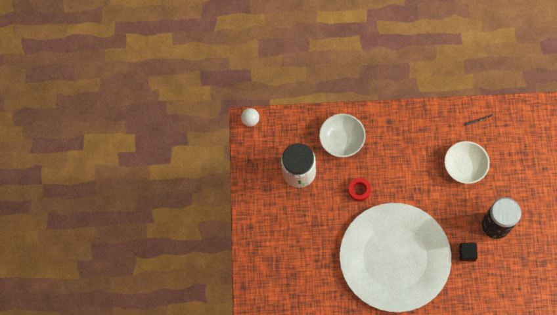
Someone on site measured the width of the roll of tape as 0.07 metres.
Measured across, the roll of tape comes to 0.07 metres.
